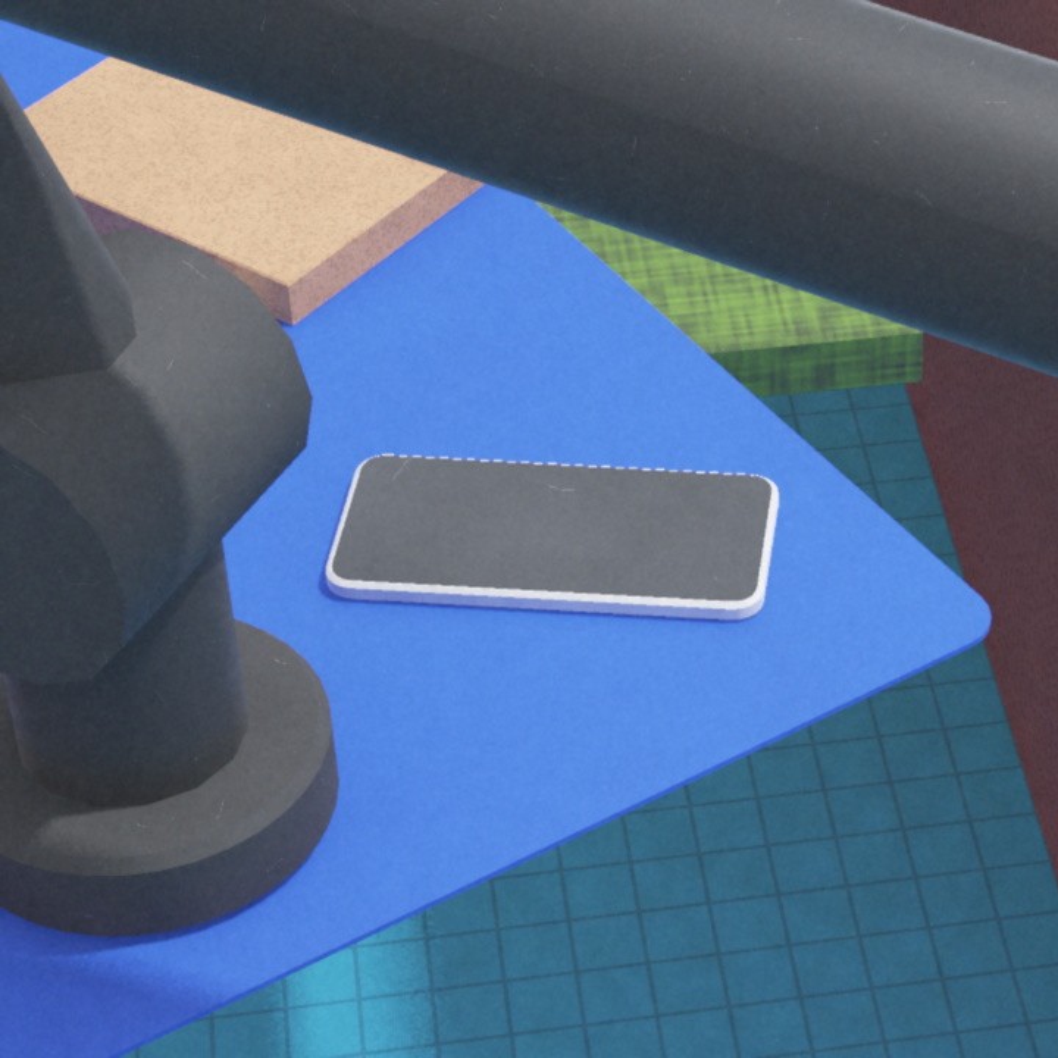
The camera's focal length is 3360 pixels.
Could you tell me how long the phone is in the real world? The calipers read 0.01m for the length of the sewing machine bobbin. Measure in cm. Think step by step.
Distance ≈ 120.2 cm
Edge pixels: (339, 525), (770, 549)
Size in pixels = √((770 − 339)² + (549 − 525)²) = 432 px
Physical size = distance × size in pixels / focal length = 120.2 × 432 / 3360 = 15.5 cm
